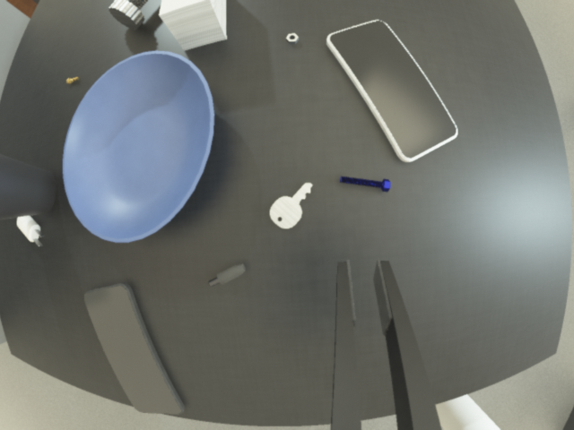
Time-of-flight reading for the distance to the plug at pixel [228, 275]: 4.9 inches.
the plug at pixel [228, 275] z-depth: 4.9 inches
